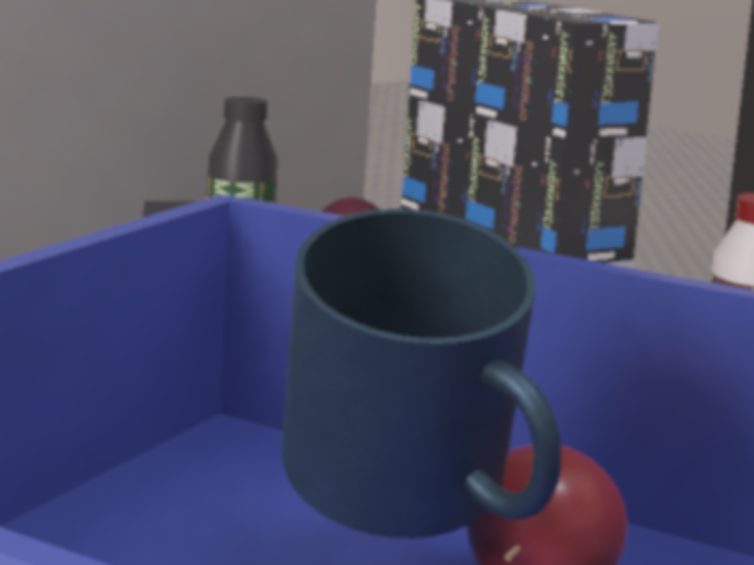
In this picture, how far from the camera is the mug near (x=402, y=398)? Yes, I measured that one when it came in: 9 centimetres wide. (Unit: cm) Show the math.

Actual size ≈ 9.0 cm (as stated)
Endpoints: (288, 373), (523, 373)
Size in the image = 523 − 288 = 235 px
Focal length ≈ 1550 px
Depth = focal length × actual size / size in the image = 1550 × 9.0 / 235 = 59.4 cm
